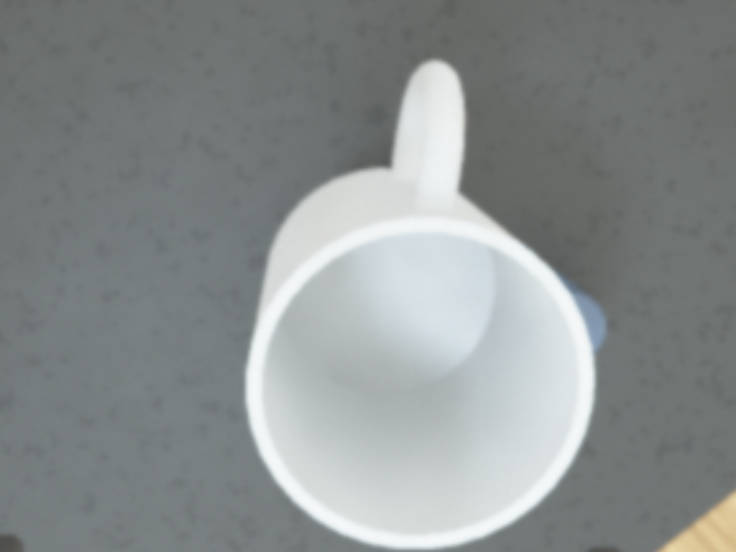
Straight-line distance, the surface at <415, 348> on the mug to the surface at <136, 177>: 11.6cm.
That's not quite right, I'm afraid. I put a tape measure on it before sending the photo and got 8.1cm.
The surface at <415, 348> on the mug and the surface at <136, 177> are 8.1cm apart.
